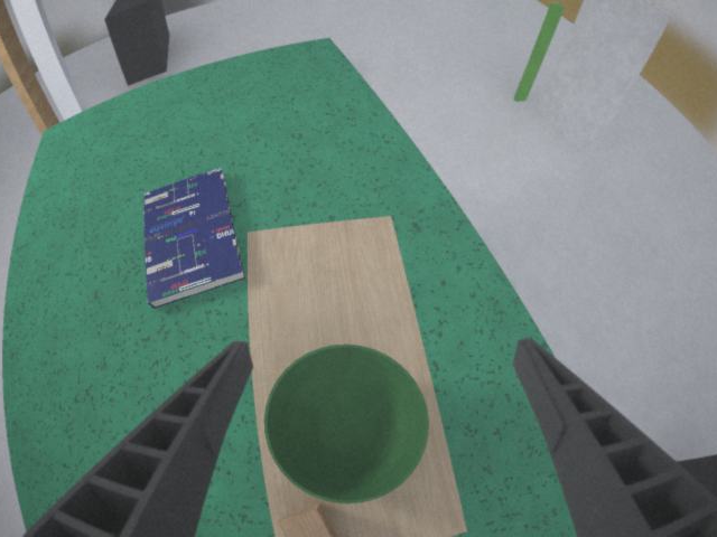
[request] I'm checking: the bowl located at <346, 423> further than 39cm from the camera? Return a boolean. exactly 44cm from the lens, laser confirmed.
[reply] True
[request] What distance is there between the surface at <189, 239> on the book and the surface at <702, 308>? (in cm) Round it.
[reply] Straight line: 302cm.
